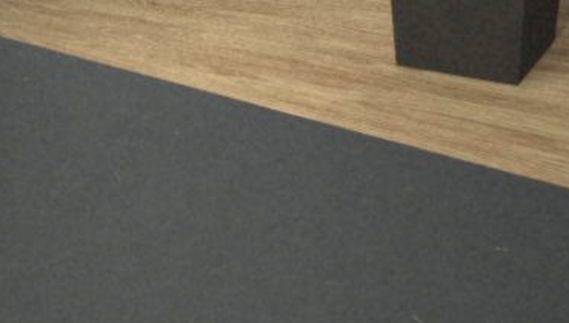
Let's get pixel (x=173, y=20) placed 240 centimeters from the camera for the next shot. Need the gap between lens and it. Approximately 207.4 centimeters.
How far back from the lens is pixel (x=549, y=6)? Approximately 140.4 centimeters.
